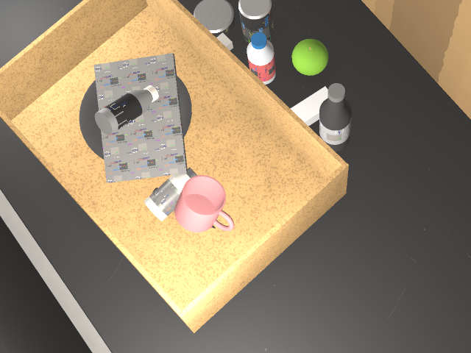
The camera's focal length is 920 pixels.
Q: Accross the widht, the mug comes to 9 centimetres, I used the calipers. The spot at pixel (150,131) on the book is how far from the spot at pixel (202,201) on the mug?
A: The segment joining the spot at pixel (202,201) on the mug and the spot at pixel (150,131) on the book has a length of 17 centimetres.
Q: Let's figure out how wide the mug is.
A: The true width of the mug is 9 centimetres.
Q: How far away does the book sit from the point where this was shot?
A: The camera is separated from the book by 176 centimetres.
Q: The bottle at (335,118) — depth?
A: Measured from the camera, the bottle at (335,118) is 166 centimetres away.
